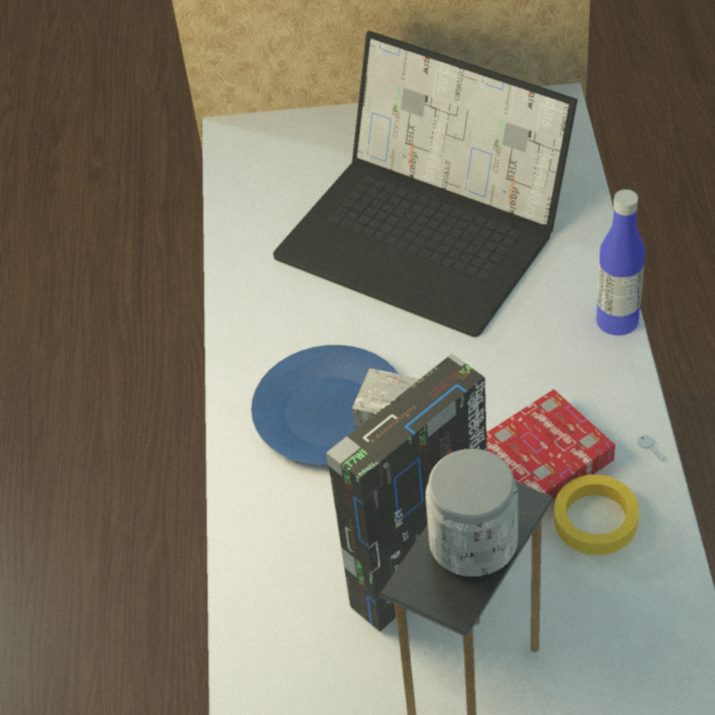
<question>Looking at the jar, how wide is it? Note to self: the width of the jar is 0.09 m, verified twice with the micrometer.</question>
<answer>0.09 m</answer>
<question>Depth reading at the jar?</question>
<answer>1.53 m</answer>
